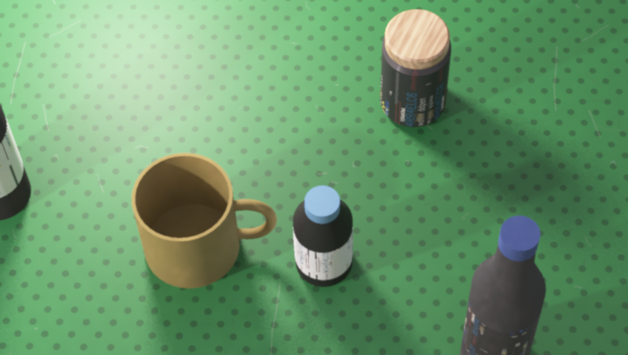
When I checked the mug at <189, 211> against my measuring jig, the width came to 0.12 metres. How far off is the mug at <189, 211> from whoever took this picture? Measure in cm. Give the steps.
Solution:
Actual size ~ 12.0 cm (from the question)
Edge pixels: (143, 171), (234, 262)
Size in the image = sqrt((234 - 143)**2 + (262 - 171)**2) = 129 px
Focal length ~ 1490 px
Depth = focal length * actual size / size in the image = 1490 * 12.0 / 129 = 138.6 cm
